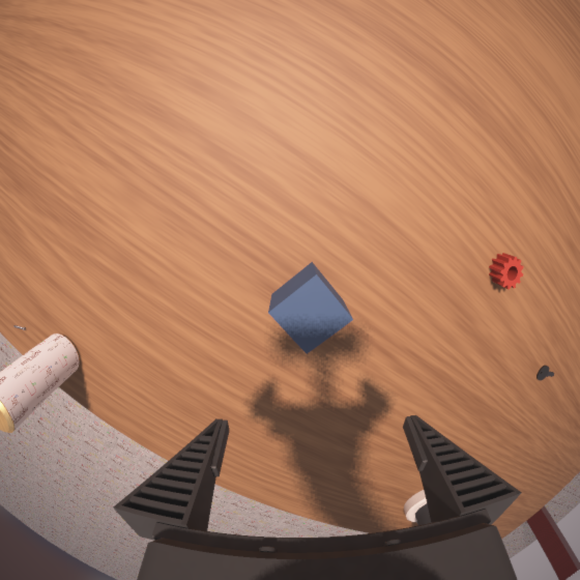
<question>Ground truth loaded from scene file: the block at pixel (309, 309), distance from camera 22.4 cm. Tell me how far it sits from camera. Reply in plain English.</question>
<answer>In camera coordinates, the block at pixel (309, 309) has a depth of 22.4 cm.</answer>
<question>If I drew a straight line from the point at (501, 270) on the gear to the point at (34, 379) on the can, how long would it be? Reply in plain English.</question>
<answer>The point at (501, 270) on the gear and the point at (34, 379) on the can are 47.2 cm apart.</answer>
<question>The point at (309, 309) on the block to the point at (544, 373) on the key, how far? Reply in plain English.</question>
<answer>The Euclidean distance from the point at (309, 309) on the block to the point at (544, 373) on the key measures 36.3 cm.</answer>
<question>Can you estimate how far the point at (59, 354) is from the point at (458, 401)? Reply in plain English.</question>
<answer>Measured in 3D, the distance from the point at (458, 401) to the point at (59, 354) is 46.8 cm.</answer>
